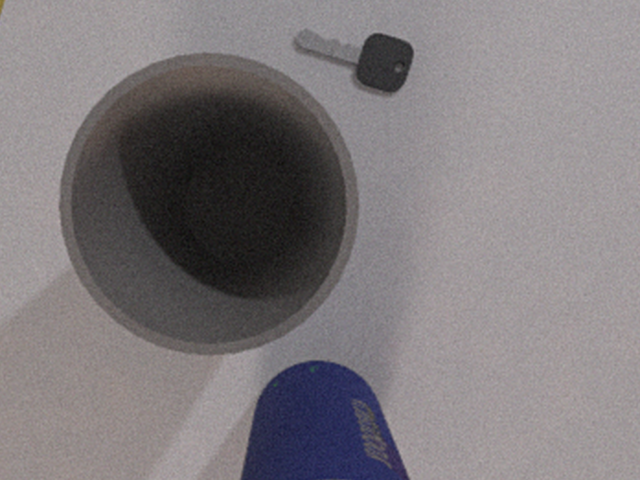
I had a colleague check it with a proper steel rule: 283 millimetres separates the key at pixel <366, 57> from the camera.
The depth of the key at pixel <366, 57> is 283 millimetres.
